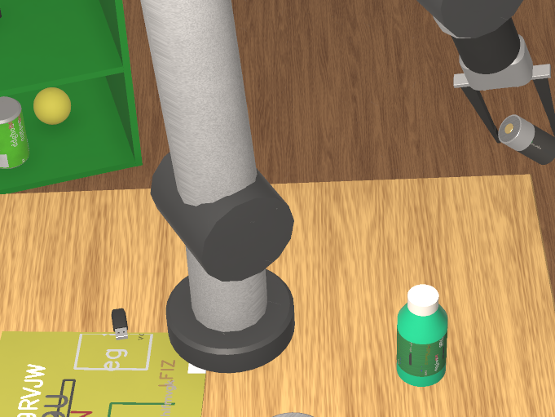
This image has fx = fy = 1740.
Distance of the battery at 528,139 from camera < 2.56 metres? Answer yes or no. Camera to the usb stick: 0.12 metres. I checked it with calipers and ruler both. yes
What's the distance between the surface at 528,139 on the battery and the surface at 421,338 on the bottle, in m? about 0.28 metres
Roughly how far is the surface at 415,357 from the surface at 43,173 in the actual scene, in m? about 1.49 metres
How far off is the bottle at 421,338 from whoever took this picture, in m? about 1.66 metres
